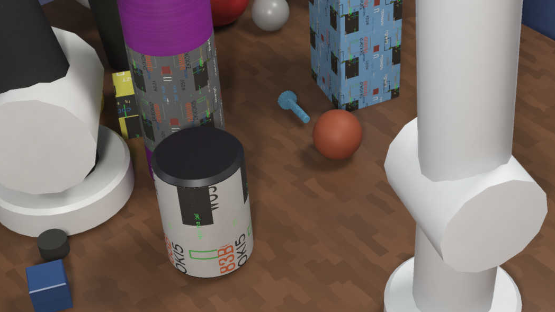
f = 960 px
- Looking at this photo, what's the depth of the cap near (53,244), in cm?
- 82.4 centimetres
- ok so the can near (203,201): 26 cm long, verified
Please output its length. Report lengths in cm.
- 26 centimetres
